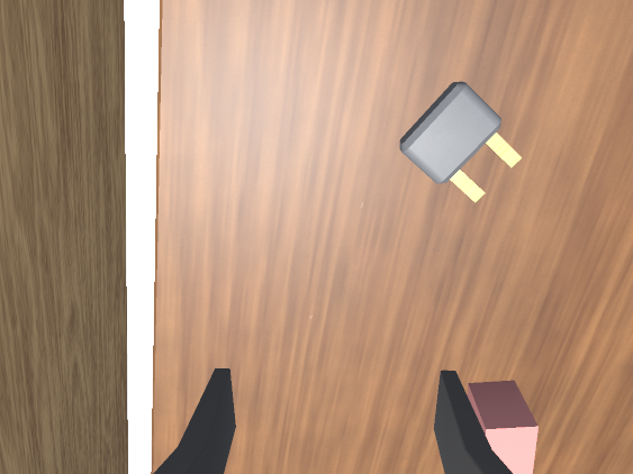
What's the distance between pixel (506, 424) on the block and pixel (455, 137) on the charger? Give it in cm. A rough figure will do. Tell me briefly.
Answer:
Just about 15 cm.
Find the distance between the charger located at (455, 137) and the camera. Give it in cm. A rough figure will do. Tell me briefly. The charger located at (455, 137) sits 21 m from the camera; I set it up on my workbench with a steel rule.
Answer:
21 m can't be right. It looks like about 21 cm.
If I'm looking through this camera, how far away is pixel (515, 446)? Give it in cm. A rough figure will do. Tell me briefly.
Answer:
That's 25 cm.
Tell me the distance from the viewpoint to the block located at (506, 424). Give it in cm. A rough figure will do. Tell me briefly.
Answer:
Roughly 25 cm from the viewpoint.
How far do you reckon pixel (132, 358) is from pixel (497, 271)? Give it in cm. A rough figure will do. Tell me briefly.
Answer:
Looks like 115 cm.
